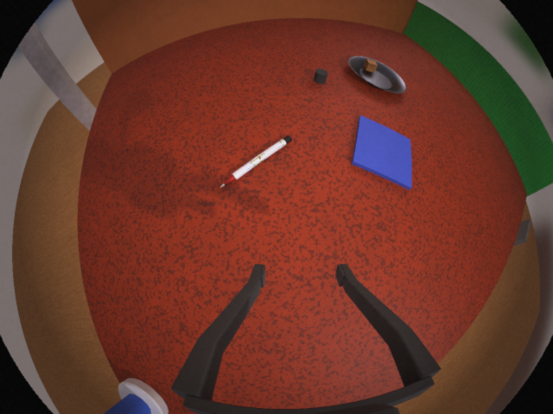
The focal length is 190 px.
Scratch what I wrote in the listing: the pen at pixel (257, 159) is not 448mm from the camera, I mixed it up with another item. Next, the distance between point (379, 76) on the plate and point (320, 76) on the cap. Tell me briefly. My estimate is 195mm.
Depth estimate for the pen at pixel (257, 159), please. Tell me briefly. Somewhere near 250mm.
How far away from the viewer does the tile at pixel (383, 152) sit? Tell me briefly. I'd estimate 266mm.
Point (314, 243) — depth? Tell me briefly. The camera is 227mm from point (314, 243).
